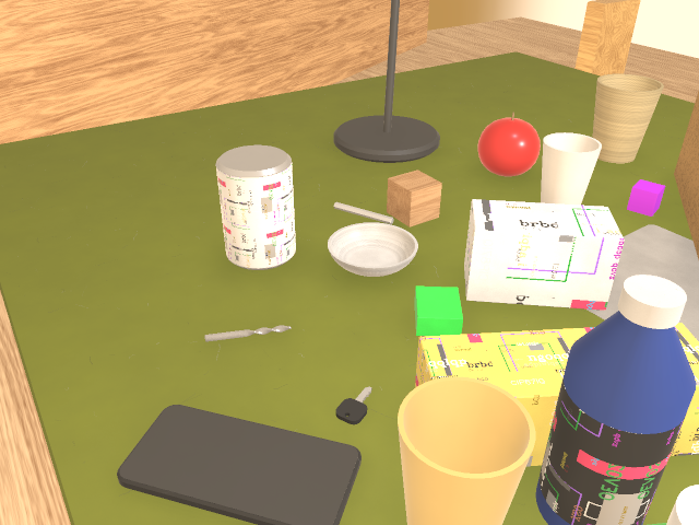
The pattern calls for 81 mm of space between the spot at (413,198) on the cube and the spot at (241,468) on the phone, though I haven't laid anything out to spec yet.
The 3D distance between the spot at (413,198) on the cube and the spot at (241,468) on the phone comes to 384 mm.
